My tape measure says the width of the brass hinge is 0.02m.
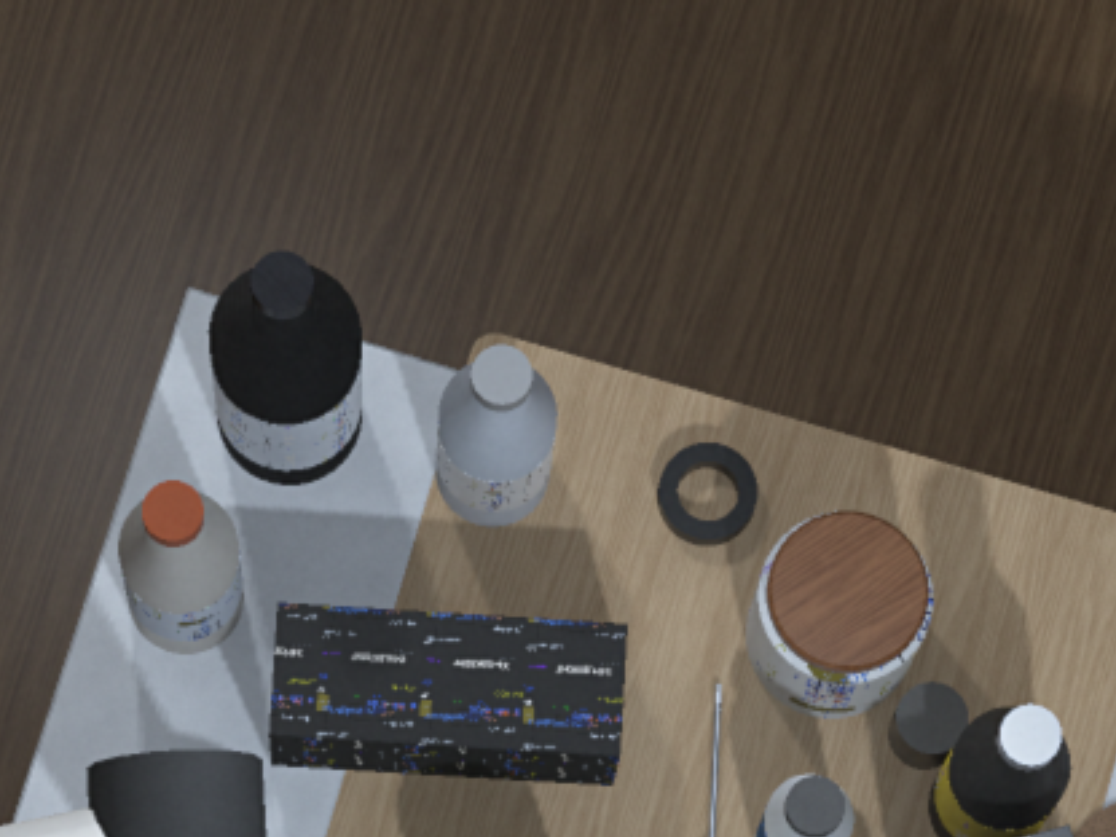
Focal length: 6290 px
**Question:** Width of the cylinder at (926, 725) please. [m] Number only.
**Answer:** 0.03

